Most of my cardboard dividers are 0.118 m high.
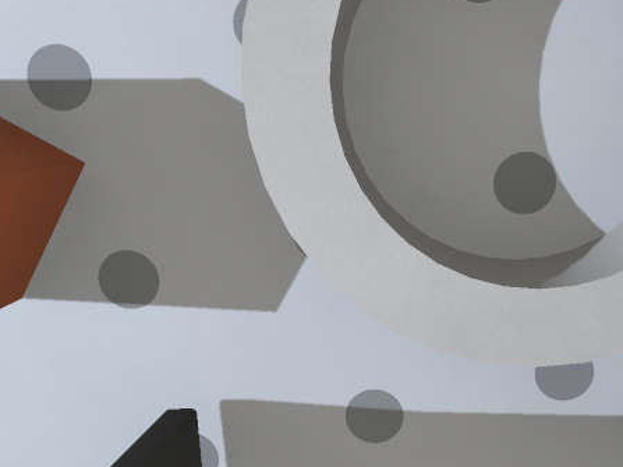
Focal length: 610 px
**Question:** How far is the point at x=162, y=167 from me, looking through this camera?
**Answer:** Depth: 0.14 m.

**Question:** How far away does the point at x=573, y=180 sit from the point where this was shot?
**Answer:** It's roughly 0.127 m from the lens.

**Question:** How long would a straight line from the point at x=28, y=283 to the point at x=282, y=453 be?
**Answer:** 0.07 m or so.

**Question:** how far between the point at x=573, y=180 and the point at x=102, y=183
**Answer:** 0.104 m or so.

